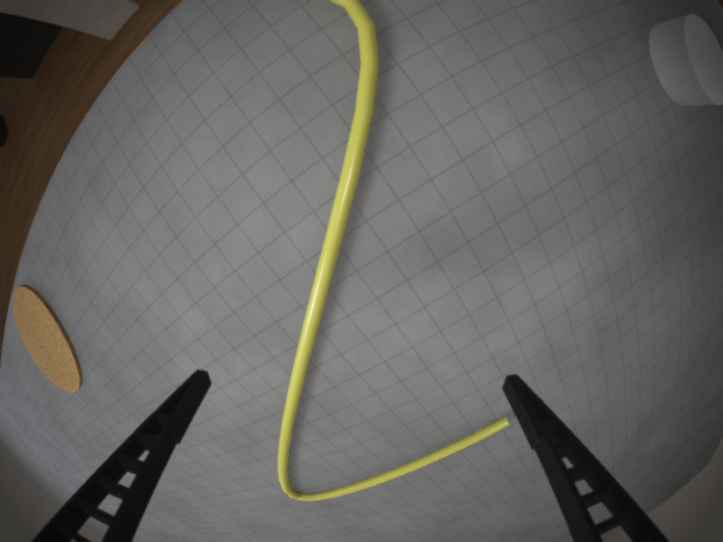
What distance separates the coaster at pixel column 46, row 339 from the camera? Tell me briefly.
Maybe 152 mm.
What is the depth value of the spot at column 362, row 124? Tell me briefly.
Estimated at 101 mm.
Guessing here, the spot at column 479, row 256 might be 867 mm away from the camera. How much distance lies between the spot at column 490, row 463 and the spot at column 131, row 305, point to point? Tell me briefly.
It's about 244 mm.
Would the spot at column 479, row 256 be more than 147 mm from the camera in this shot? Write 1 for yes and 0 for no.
0
